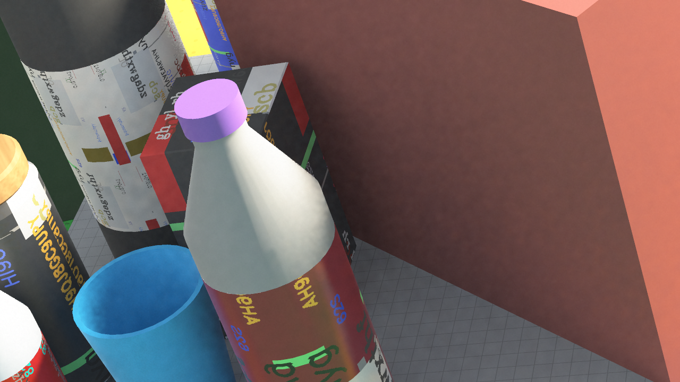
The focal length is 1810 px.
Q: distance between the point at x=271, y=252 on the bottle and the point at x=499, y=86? ~5.2 inches
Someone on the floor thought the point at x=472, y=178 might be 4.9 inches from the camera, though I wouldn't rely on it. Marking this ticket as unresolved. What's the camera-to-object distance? ~35.8 inches
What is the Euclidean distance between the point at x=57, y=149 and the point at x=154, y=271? ~75 inches
